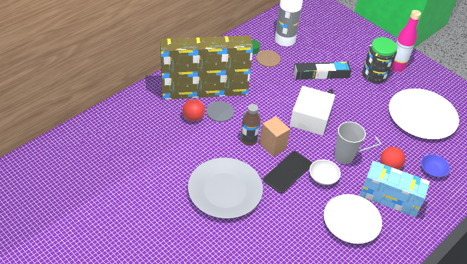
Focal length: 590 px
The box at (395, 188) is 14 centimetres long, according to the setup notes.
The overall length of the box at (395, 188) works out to 14 centimetres.
